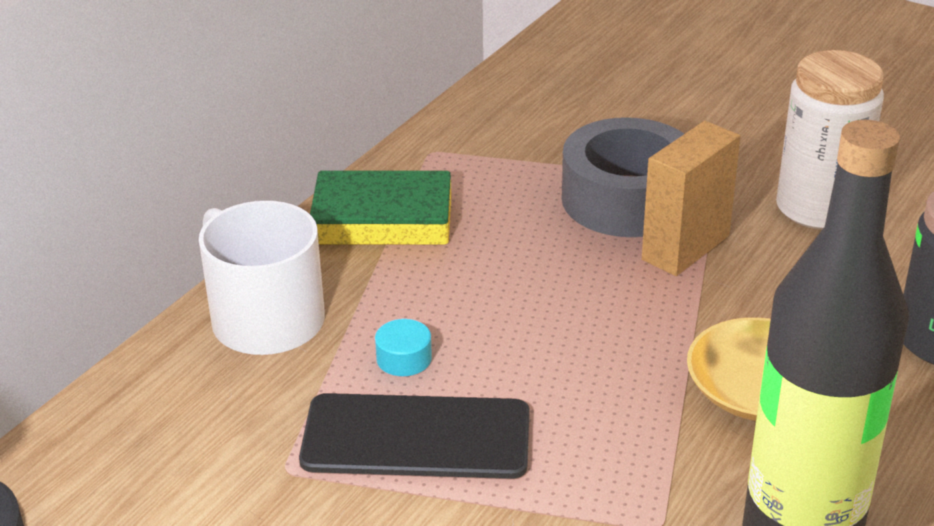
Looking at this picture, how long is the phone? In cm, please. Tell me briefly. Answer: It's about 15.5cm long.
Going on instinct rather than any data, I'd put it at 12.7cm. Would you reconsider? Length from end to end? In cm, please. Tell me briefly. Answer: I'd say 15.5cm.
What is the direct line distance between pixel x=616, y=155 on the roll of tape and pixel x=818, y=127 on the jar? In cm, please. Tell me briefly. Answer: Roughly 18.9cm.
